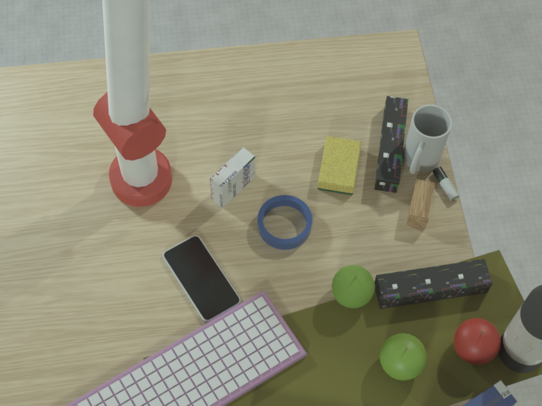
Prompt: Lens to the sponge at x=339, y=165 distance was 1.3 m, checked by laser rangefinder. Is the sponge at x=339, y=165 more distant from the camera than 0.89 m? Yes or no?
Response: Yes.

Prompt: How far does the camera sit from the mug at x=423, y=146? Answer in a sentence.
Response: The depth is 1.26 m.

